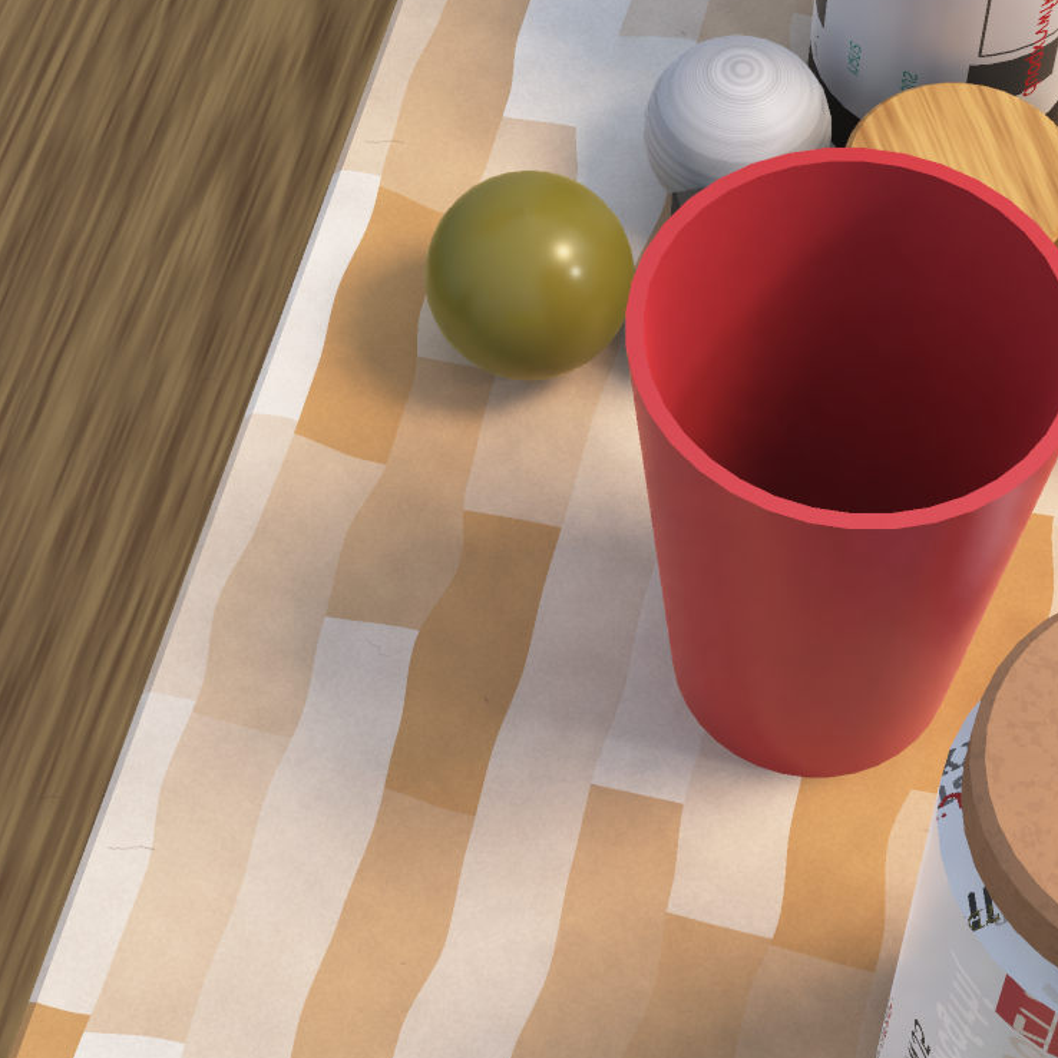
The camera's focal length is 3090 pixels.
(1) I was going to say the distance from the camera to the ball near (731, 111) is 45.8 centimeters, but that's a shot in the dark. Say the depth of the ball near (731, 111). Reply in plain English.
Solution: I'd estimate 63.5 centimeters.
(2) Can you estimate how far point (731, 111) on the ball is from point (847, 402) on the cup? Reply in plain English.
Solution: Looks like 8 centimeters.
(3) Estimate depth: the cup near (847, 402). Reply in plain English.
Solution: It's 58.5 centimeters away.
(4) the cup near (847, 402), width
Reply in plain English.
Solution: It's about 7.5 centimeters across.
